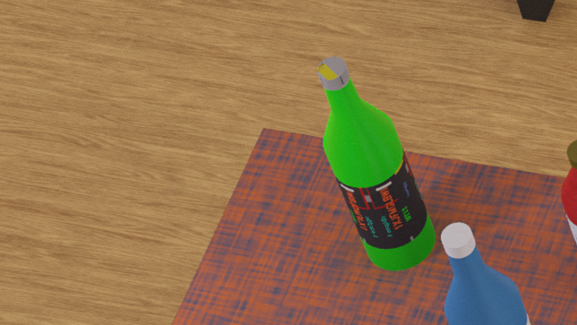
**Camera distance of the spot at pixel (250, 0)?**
17.5 feet, roughly.

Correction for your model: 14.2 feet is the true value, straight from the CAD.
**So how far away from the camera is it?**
That's given as 14.2 feet.

